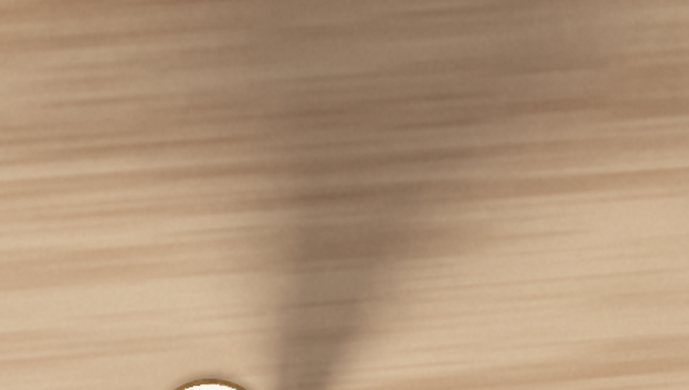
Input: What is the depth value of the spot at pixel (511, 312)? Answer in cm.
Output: 14.5 cm
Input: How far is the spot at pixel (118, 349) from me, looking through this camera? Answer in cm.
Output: 13.4 cm
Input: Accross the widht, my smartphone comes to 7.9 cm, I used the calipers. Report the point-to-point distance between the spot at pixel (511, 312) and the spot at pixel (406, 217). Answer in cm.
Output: 3.2 cm
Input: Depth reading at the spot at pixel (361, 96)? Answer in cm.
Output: 12.5 cm
